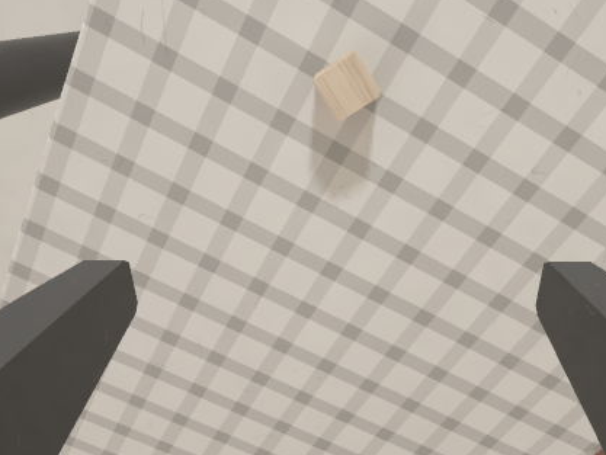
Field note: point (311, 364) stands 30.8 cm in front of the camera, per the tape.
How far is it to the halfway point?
That would be 15.4 cm.
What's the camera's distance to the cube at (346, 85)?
That's 20.7 cm.
